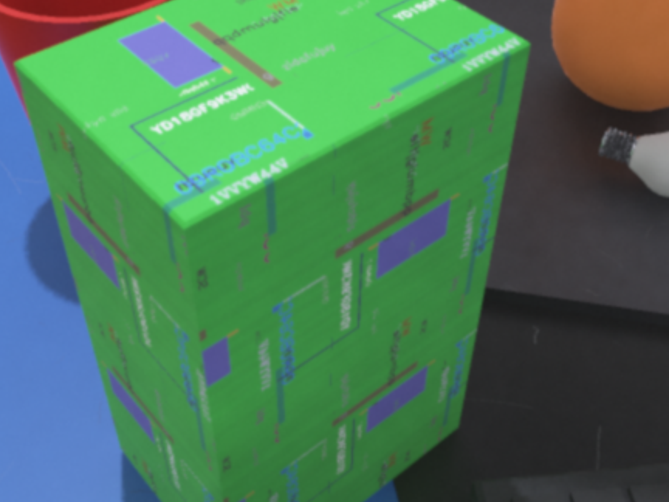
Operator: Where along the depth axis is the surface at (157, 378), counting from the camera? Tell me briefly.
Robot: Close to 232 millimetres.
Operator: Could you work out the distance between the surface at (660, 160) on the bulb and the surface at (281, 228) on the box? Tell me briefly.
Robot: Roughly 249 millimetres.
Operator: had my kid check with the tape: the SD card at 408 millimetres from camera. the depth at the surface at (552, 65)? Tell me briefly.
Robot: Looks like 470 millimetres.
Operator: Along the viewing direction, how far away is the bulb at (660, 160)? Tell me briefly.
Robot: 383 millimetres from the camera.
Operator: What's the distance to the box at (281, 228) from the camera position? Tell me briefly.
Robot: Approximately 186 millimetres.
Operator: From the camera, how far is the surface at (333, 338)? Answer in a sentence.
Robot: Its depth is about 227 millimetres.
